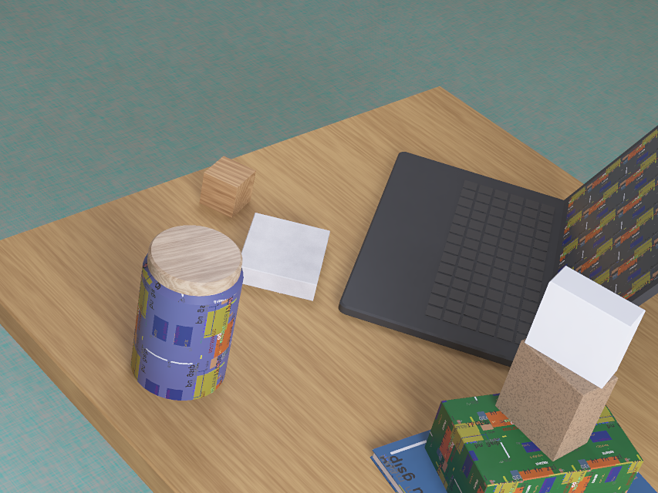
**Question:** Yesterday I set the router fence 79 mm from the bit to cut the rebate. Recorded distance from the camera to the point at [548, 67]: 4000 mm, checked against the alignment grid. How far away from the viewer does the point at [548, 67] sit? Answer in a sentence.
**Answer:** Measured from the camera, the point at [548, 67] is 4000 mm away.

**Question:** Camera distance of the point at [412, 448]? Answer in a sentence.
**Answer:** The range from the camera to the point at [412, 448] is 1377 mm.

